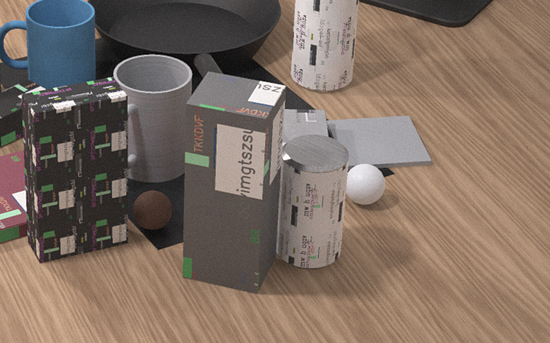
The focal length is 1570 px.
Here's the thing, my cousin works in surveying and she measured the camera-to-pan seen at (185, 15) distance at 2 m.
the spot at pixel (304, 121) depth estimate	1.75 m.
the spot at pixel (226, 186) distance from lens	1.47 m.
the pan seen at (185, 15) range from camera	2 m.
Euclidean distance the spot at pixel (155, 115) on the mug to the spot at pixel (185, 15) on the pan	0.39 m.
